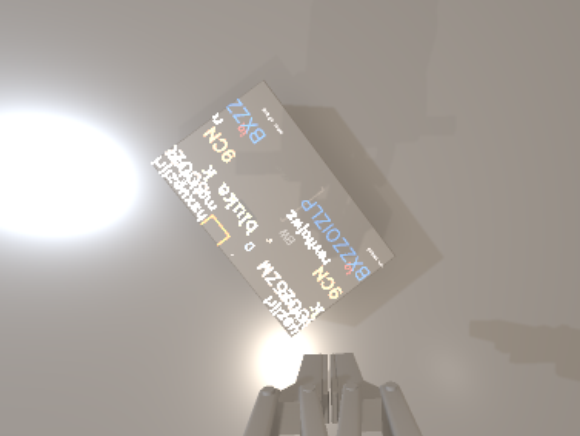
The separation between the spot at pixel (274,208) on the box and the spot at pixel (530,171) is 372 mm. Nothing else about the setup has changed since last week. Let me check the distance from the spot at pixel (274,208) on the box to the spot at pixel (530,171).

372 mm.

